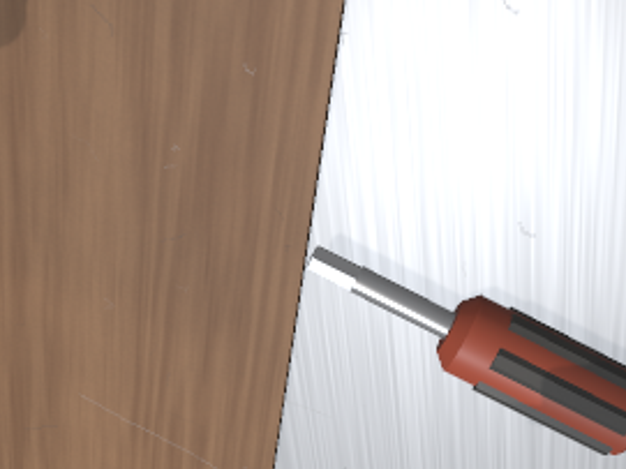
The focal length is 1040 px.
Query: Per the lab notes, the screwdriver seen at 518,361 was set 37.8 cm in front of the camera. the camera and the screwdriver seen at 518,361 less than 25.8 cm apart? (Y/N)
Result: N.
